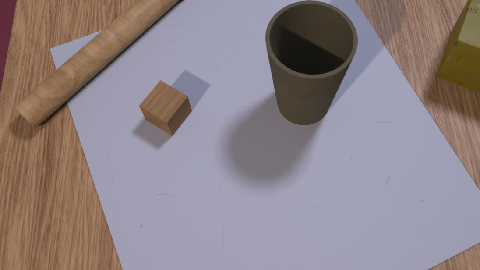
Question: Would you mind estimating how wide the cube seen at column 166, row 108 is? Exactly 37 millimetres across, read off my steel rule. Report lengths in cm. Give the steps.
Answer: Real size = 3.7 cm (from the question)
There's nothing to calculate: the width is 3.7 cm.
